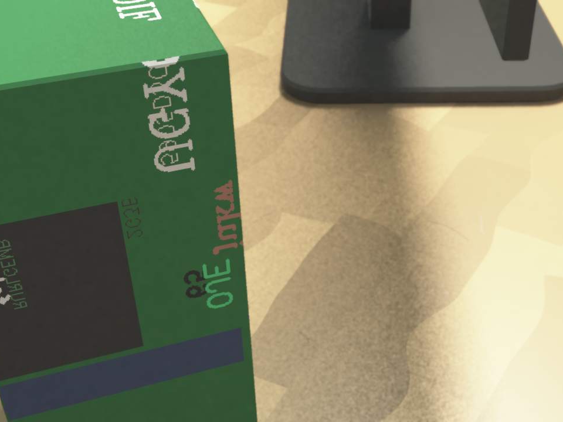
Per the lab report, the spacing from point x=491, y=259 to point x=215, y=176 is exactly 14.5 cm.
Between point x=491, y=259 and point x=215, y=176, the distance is 14.5 cm.
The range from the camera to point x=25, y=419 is 15 cm.
